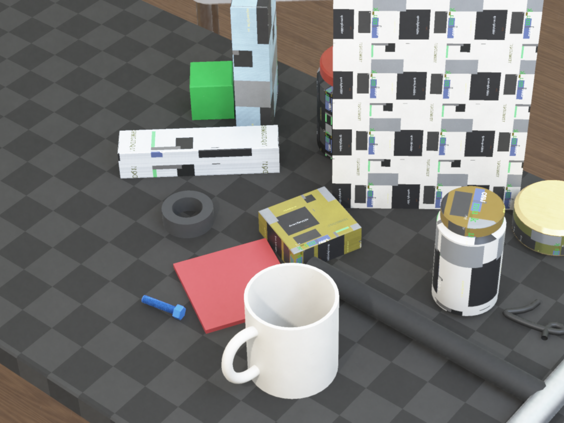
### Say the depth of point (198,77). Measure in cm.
157

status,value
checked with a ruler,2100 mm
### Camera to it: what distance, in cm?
210

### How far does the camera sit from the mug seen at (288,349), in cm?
165

